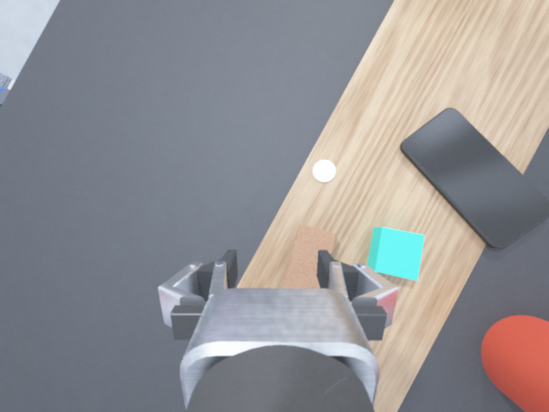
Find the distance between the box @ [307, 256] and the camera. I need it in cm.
21.8
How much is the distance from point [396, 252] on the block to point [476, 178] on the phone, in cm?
11.5
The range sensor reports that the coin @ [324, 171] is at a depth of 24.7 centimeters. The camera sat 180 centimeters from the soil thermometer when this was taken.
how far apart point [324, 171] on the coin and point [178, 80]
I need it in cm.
22.8
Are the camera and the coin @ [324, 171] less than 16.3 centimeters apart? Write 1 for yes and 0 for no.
0
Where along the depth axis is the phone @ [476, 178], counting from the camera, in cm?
21.9
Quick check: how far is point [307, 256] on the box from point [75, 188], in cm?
32.2
